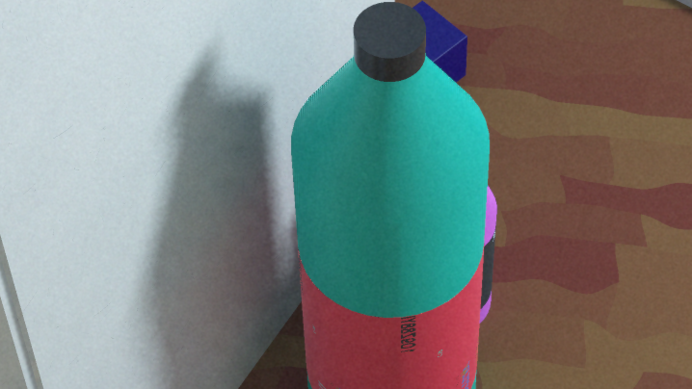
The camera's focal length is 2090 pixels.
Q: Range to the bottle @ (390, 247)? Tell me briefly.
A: The depth is 0.916 m.
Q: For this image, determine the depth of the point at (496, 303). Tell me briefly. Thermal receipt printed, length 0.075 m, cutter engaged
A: Its depth is about 1.148 m.
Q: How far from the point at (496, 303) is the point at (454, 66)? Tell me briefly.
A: About 0.154 m.
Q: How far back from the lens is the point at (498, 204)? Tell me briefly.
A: About 1.186 m from the camera.
